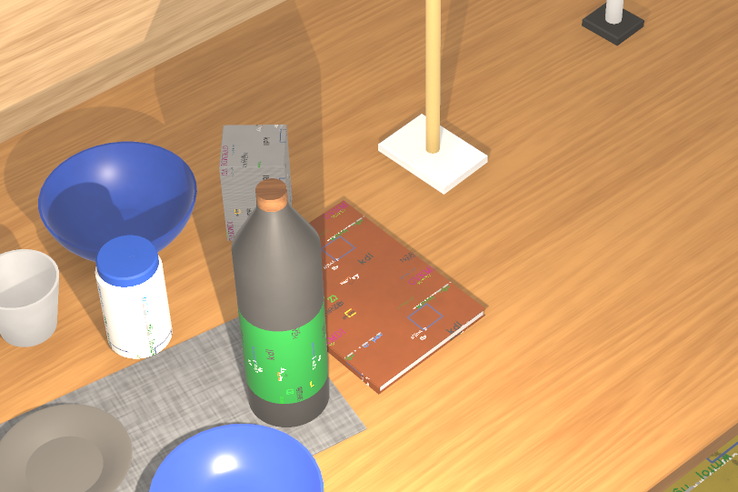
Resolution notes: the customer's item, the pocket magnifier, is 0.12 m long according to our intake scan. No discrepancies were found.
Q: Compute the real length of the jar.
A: 0.14 m
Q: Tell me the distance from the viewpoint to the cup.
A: 1.95 m
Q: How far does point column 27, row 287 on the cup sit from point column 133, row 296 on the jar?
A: 0.18 m
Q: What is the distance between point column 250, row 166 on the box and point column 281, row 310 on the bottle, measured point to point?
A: 0.29 m
